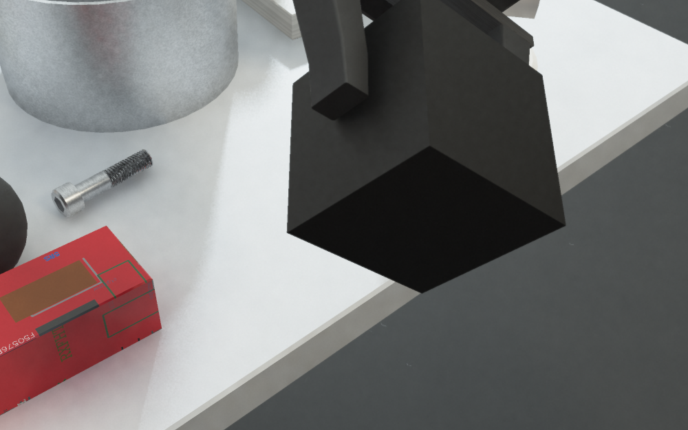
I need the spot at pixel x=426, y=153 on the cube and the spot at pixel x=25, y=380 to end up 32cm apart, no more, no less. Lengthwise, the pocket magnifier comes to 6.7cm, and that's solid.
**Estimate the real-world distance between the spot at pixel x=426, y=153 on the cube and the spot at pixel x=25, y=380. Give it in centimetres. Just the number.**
27.2

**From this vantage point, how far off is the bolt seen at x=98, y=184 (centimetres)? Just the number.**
52.5

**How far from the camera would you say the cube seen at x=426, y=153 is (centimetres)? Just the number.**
22.9

